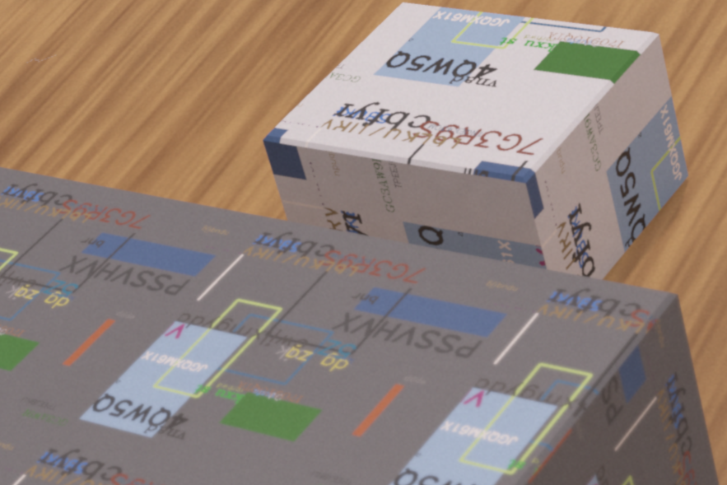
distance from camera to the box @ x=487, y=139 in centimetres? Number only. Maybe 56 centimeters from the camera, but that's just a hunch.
49.7
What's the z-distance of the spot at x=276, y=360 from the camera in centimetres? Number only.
40.8
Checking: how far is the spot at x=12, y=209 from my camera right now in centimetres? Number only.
46.4
